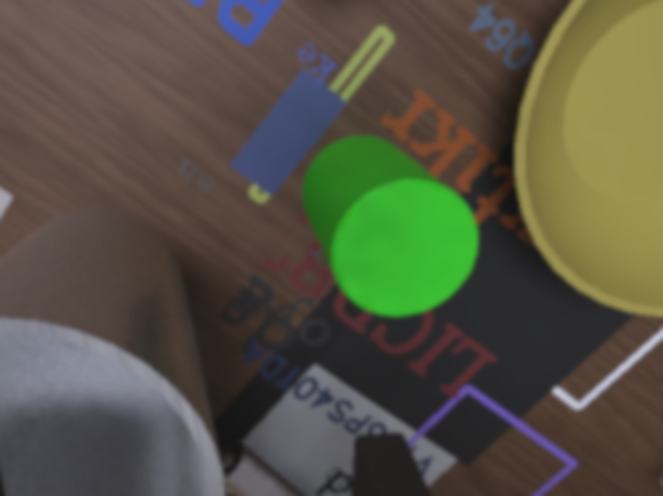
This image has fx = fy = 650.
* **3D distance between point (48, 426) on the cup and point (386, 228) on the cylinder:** 124 millimeters
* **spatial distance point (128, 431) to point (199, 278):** 63 millimeters
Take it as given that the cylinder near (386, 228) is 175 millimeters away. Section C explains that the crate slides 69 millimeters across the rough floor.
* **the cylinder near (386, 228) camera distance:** 175 millimeters
